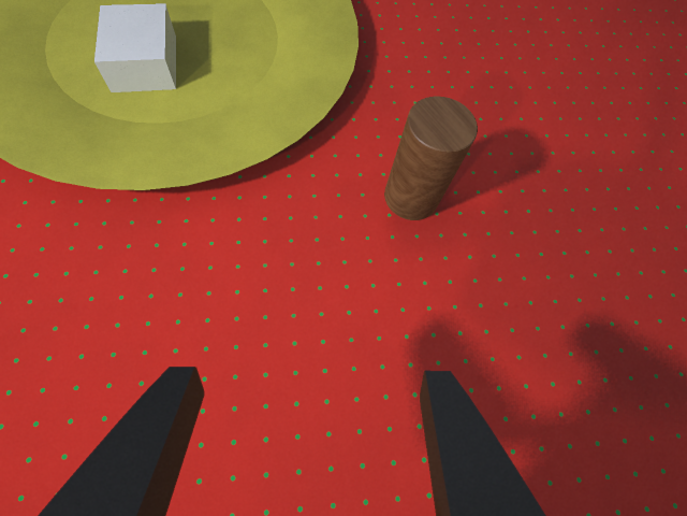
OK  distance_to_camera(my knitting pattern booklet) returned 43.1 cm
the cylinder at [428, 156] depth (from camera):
18.8 cm.
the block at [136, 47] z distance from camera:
24.1 cm.
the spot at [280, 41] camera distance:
28.3 cm.
